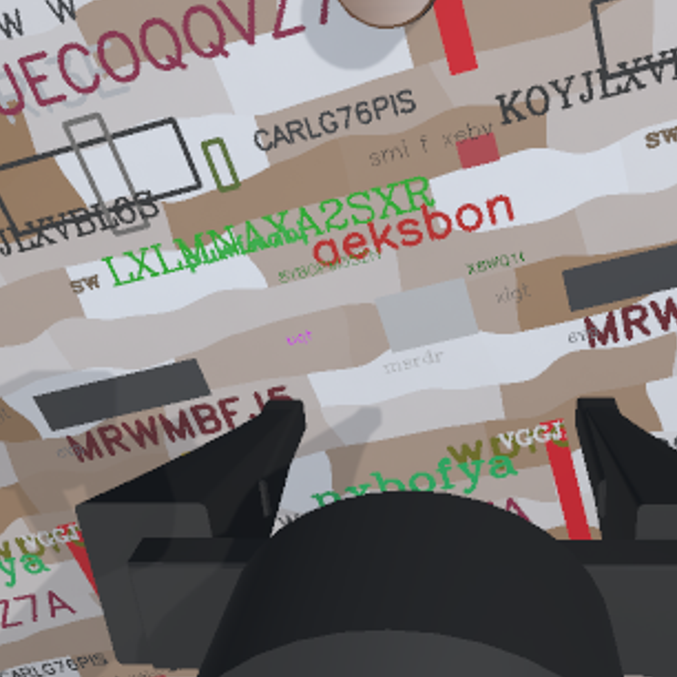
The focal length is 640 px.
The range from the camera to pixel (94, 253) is 0.293 m.
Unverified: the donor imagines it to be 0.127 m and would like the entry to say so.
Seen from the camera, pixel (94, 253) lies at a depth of 0.293 m.
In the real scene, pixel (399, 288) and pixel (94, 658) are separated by 0.29 m, point to point.
